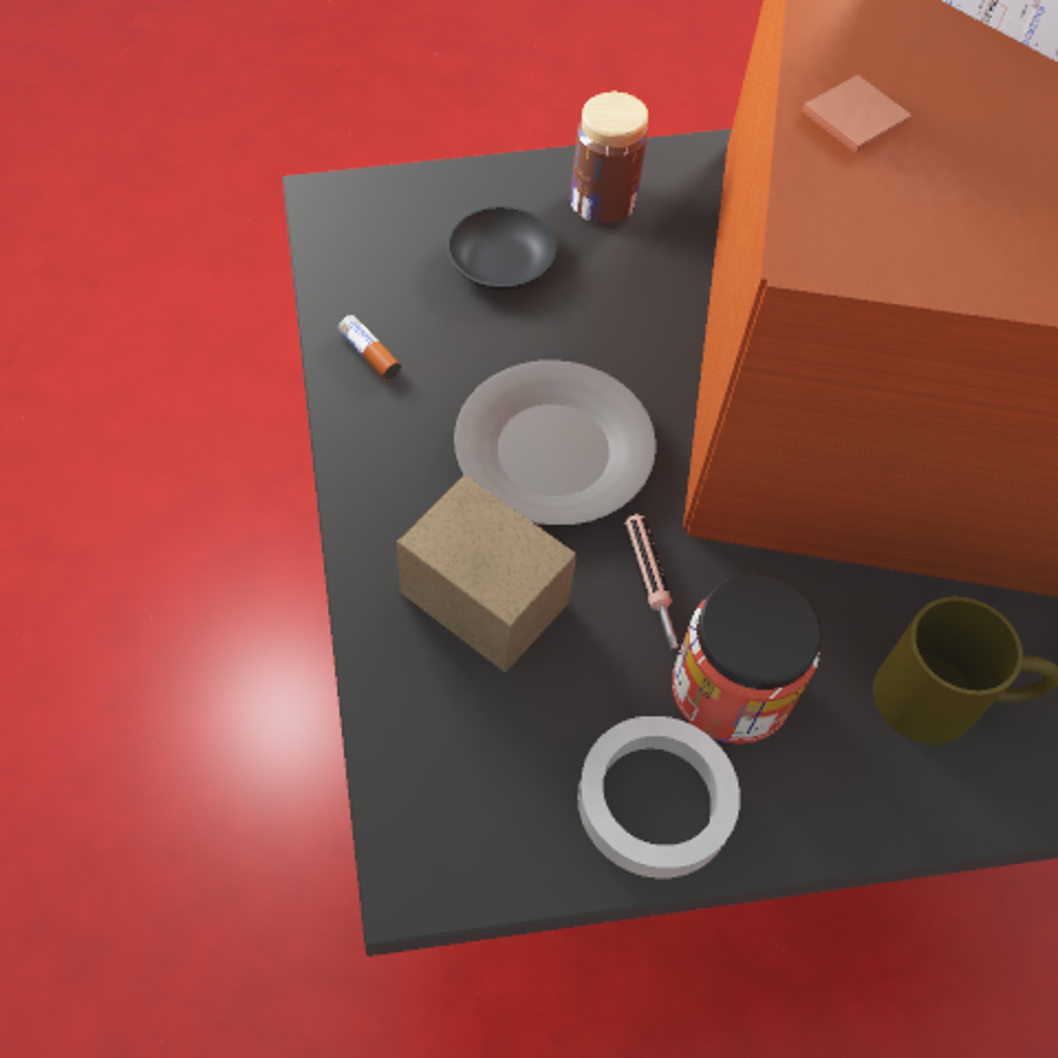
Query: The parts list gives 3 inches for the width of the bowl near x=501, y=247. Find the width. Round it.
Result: 3 inches
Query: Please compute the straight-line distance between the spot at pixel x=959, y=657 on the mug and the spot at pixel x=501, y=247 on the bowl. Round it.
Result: 16 inches
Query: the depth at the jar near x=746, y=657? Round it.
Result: 25 inches
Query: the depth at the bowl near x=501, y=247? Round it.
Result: 35 inches
